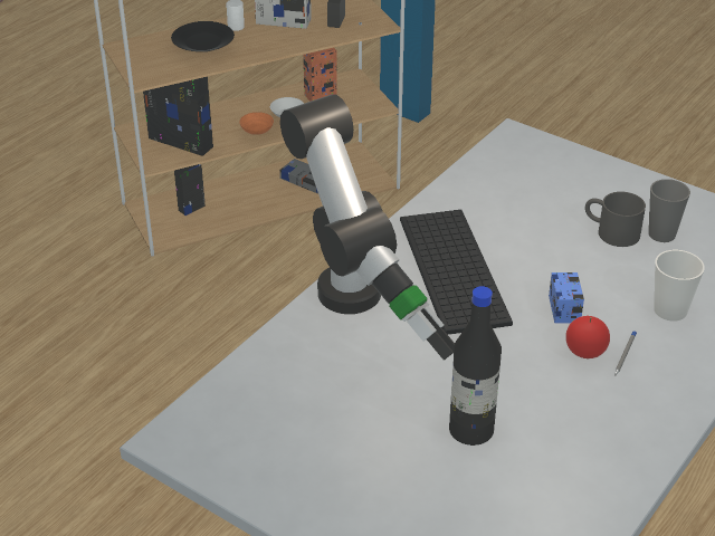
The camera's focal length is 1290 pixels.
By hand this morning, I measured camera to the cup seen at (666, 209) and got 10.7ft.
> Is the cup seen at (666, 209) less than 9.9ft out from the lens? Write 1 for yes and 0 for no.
0
